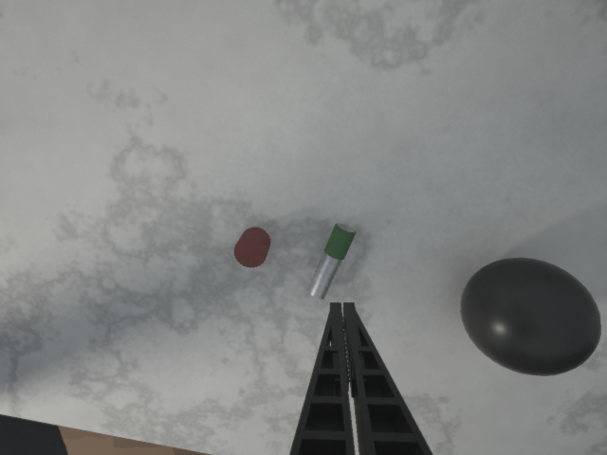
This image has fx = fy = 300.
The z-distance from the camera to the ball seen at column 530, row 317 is 15.3 centimetres.
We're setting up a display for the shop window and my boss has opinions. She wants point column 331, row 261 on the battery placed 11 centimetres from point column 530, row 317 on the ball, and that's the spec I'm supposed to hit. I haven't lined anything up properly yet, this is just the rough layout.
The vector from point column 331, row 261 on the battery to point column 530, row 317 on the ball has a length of 10.7 centimetres.
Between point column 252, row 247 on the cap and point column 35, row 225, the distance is 14.8 centimetres.
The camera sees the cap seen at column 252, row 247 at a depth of 18.4 centimetres.
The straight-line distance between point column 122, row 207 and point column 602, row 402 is 39.1 centimetres.
